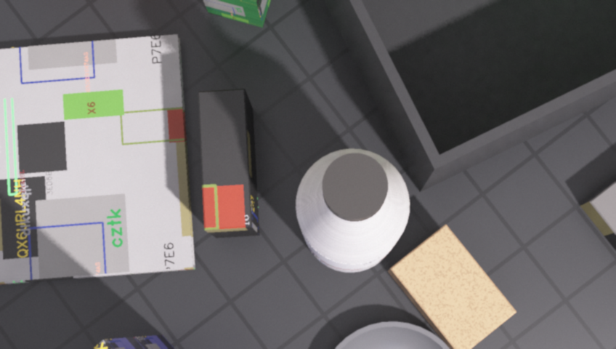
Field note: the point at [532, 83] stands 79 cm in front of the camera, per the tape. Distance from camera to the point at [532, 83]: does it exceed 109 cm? No
